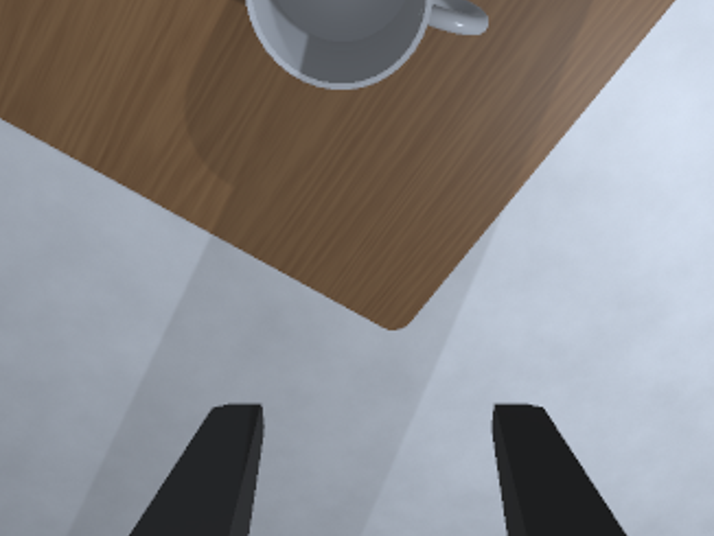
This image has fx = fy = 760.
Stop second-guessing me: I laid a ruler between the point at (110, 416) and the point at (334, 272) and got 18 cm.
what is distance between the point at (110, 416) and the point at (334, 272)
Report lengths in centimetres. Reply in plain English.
I get 18 cm.
